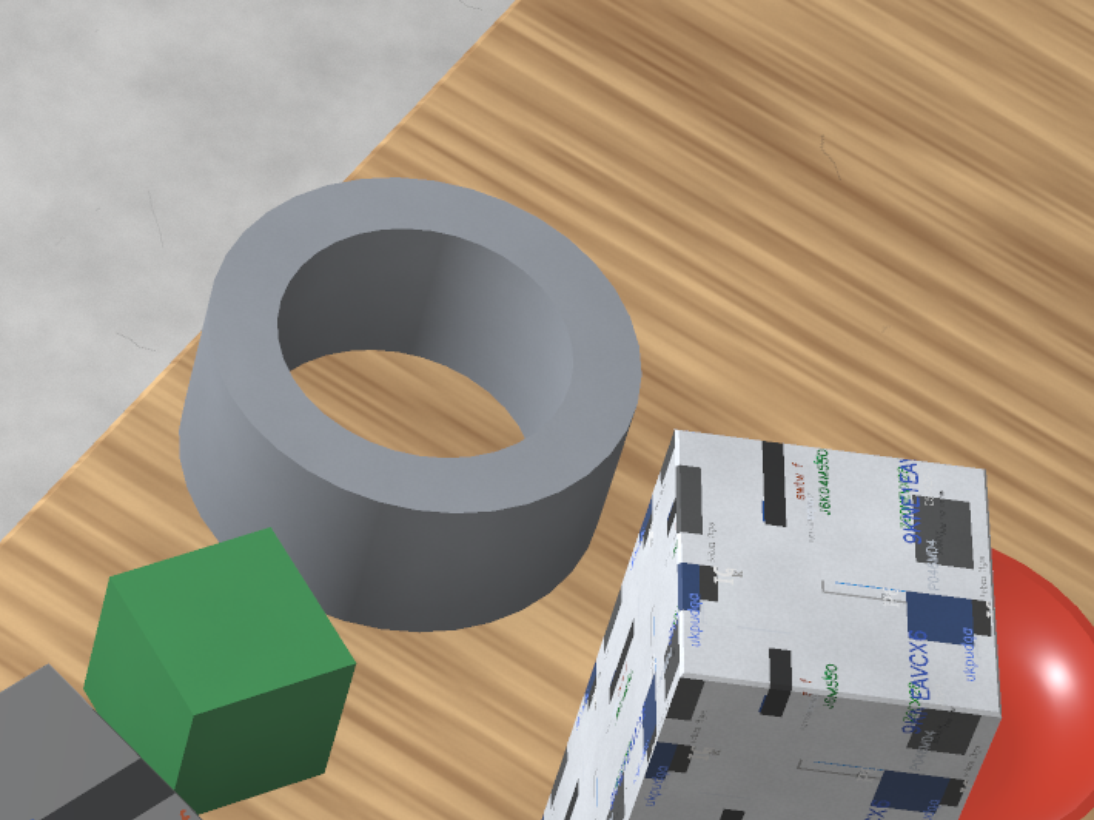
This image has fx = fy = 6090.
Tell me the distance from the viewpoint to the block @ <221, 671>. 1.46 m
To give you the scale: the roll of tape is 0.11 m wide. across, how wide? 0.11 m
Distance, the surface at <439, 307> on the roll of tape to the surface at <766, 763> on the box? 0.3 m
